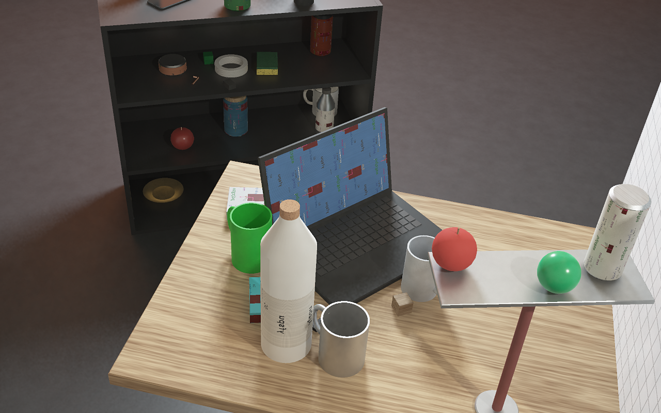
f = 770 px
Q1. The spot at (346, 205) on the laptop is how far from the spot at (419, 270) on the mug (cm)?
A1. 27.5 centimetres

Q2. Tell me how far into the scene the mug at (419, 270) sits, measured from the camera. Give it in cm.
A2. 138.7 centimetres

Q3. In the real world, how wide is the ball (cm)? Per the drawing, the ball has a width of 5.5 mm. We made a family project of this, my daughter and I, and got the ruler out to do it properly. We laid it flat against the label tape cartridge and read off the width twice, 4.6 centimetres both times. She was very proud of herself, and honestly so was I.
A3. It looks closer to 5.5 centimetres, so I'd double-check that 5.5 mm.

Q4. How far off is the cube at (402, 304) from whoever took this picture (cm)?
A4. 139.1 centimetres

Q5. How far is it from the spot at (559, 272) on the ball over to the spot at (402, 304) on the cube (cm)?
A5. 43.5 centimetres

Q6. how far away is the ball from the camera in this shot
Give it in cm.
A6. 99.9 centimetres

